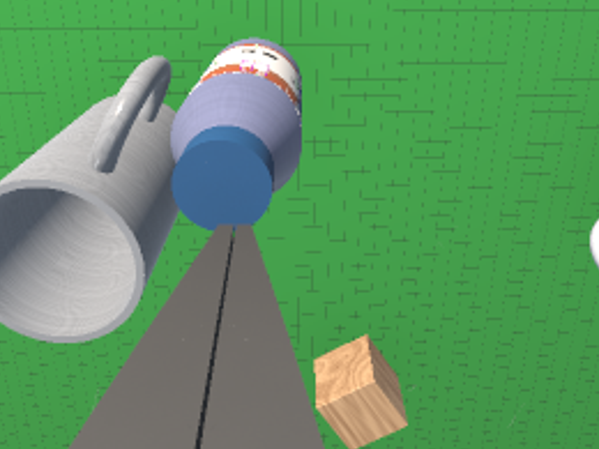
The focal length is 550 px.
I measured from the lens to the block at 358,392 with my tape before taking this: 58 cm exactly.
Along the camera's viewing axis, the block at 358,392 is 58 cm out.
